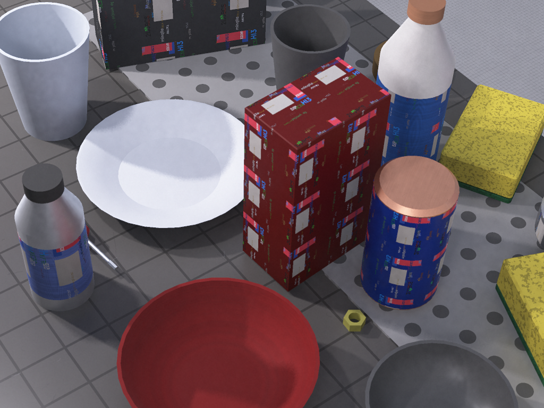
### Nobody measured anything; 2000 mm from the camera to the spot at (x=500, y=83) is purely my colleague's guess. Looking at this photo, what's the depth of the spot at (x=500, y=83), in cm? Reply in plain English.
The spot at (x=500, y=83) has a depth from the camera of 249.2cm.

